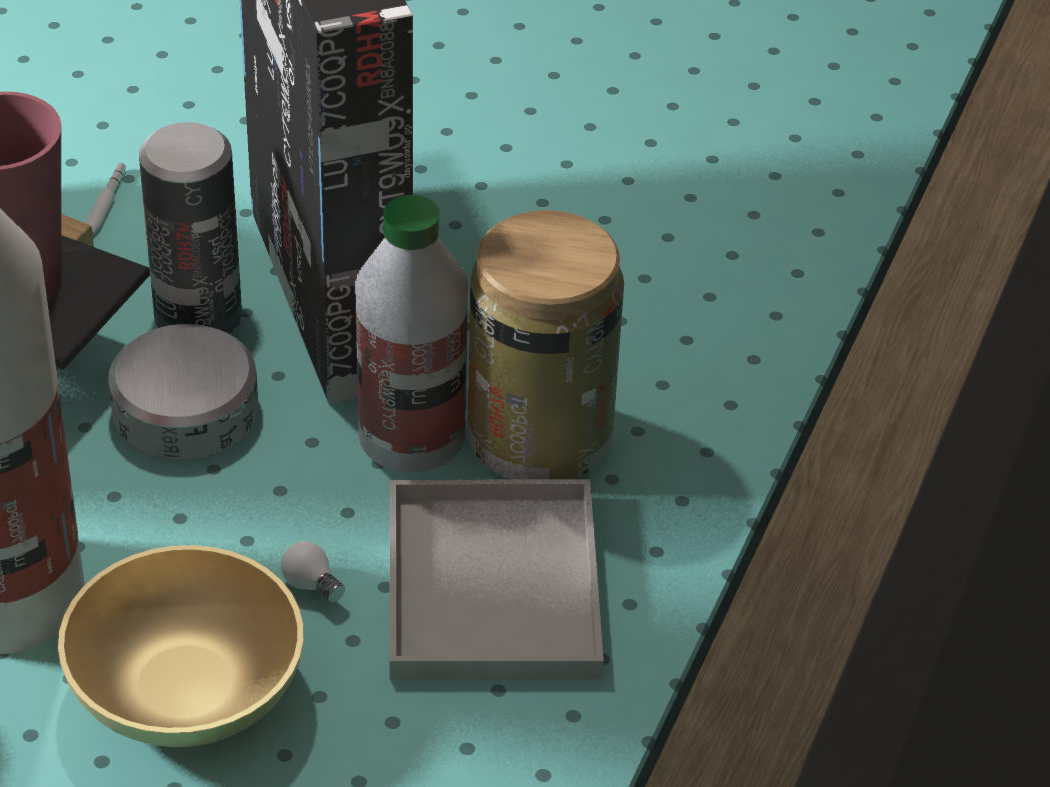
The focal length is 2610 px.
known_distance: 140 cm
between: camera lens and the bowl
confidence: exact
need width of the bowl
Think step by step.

Distance from the camera ≈ 140.0 cm (from the question)
Opposite edges: (58, 646), (301, 646)
Size in the image = 301 - 58 = 243 px
Real size = distance from the camera * size in the image / focal length = 140.0 * 243 / 2610 = 13.0 cm
